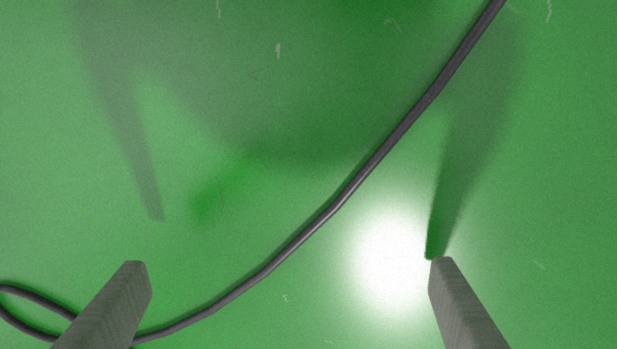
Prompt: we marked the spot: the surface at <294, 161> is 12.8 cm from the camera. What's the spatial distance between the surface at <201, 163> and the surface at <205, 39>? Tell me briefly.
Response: Straight line: 4.1 cm.

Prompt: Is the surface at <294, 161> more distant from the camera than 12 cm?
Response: yes

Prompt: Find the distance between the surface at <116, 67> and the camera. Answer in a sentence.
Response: It's 12.4 cm away.

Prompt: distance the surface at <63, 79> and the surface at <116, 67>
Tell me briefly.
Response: 2 cm

